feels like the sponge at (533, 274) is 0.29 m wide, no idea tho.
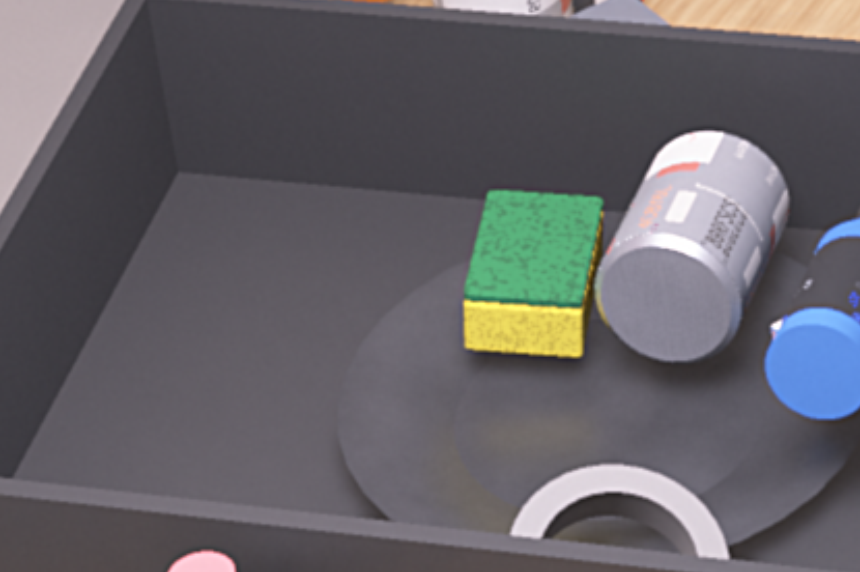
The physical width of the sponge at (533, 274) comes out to 0.06 m.
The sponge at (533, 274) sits 2.41 m from the camera.
